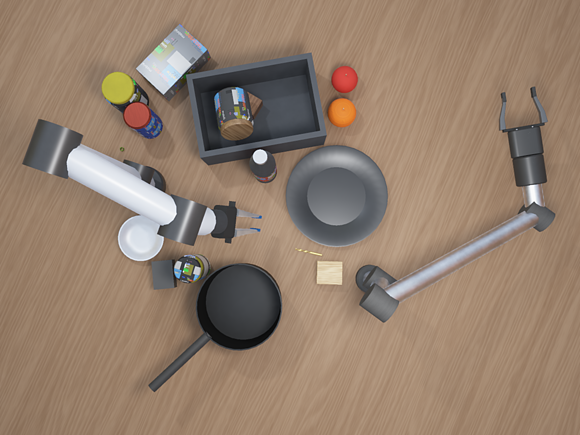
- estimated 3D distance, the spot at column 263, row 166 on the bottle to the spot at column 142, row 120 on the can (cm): 32
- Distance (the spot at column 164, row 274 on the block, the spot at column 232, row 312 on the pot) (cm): 19
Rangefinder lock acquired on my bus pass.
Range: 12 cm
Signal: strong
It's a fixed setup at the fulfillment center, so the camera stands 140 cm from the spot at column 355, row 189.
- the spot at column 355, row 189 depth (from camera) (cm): 140
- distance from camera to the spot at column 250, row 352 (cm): 138
